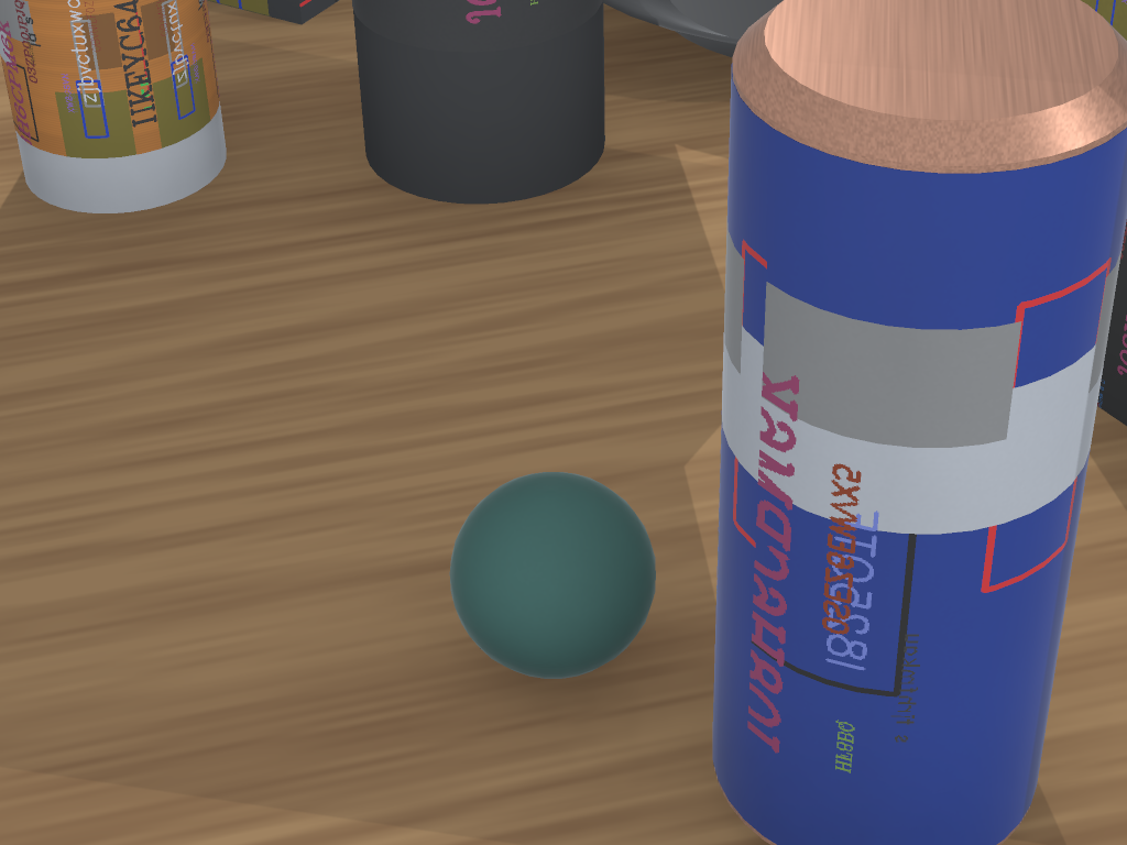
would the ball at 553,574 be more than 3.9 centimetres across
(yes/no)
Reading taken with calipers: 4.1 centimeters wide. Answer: Yes
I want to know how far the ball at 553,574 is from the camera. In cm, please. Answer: 40.9 centimetres
